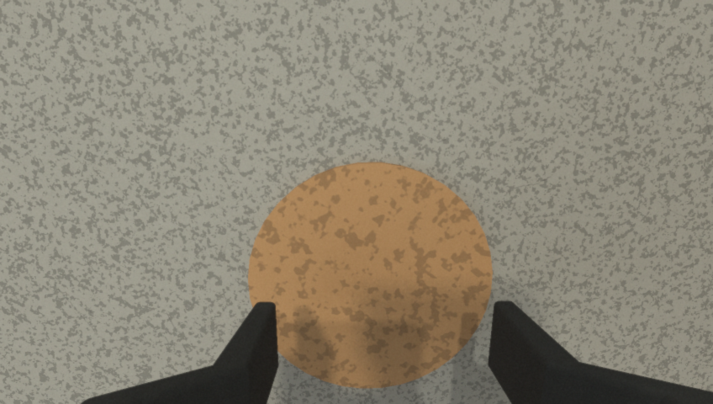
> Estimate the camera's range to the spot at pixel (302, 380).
Maybe 0.126 m.
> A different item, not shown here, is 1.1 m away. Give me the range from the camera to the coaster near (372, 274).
It's roughly 0.112 m from the lens.
